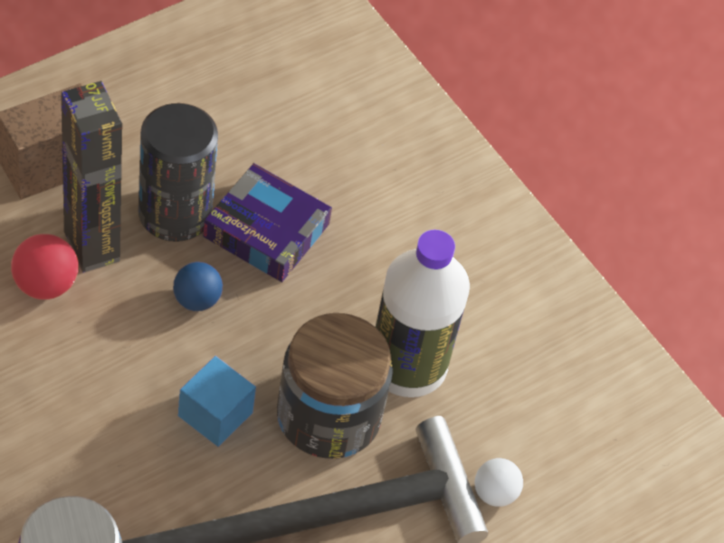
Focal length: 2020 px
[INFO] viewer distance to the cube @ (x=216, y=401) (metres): 1.67
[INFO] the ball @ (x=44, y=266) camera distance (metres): 1.71
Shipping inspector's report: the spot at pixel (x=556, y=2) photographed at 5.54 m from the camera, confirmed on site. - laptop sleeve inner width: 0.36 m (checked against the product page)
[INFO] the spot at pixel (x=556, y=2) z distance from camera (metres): 5.54
